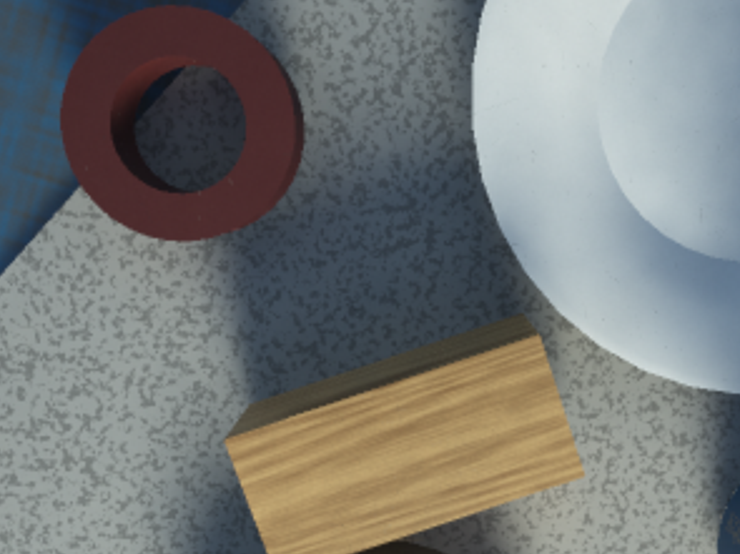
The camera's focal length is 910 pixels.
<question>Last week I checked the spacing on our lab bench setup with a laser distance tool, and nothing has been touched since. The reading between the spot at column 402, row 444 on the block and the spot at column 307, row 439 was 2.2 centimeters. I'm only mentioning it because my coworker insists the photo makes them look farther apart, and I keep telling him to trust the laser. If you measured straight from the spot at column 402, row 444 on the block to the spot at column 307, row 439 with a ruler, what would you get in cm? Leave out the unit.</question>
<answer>2.2</answer>
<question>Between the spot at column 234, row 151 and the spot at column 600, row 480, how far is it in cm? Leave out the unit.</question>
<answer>13.1</answer>
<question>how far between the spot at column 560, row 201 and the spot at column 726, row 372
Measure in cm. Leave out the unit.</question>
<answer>6</answer>
